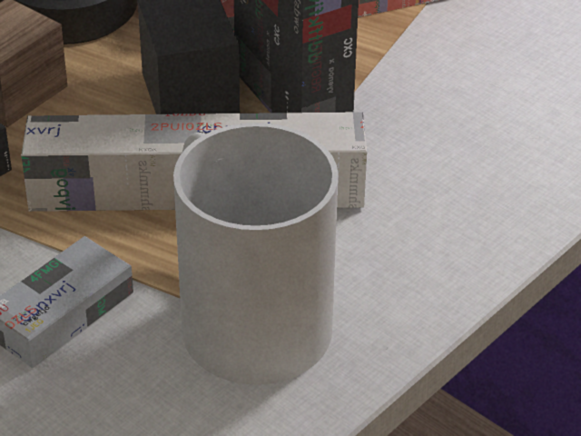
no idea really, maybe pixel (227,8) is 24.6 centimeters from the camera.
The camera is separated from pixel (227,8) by 105.5 centimeters.
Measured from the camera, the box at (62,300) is 86.6 centimeters away.
